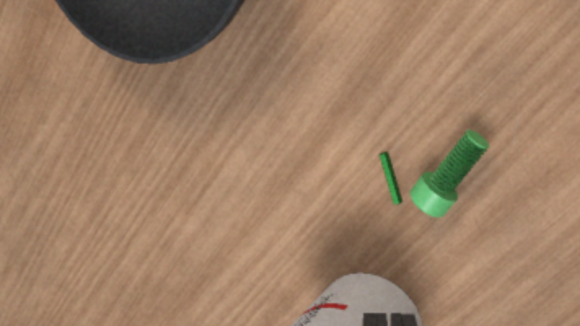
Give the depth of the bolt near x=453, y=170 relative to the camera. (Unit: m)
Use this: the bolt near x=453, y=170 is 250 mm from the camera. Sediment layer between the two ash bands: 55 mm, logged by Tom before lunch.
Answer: 0.25 m
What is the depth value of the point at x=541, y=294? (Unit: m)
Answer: 0.26 m
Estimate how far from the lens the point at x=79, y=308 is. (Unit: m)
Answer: 0.416 m
